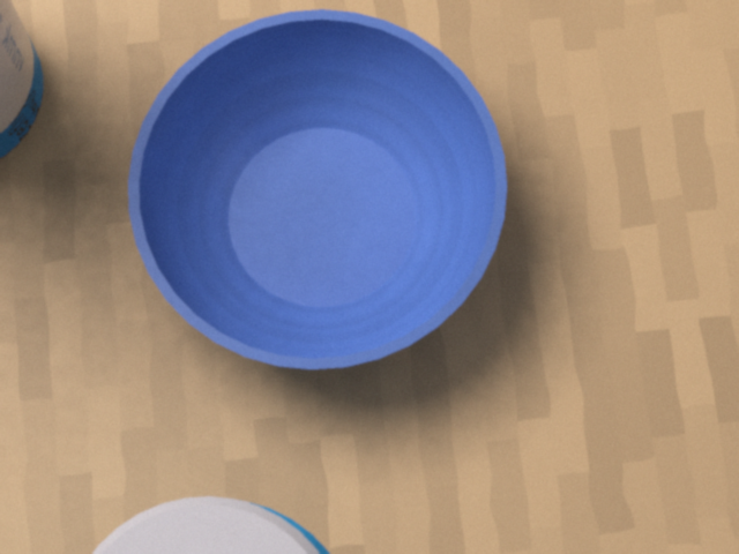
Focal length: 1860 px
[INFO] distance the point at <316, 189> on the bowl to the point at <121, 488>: 101 mm
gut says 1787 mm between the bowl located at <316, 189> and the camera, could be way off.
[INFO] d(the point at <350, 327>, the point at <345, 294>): 13 mm
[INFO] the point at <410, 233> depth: 529 mm
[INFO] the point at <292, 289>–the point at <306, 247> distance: 13 mm
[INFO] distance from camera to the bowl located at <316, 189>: 534 mm
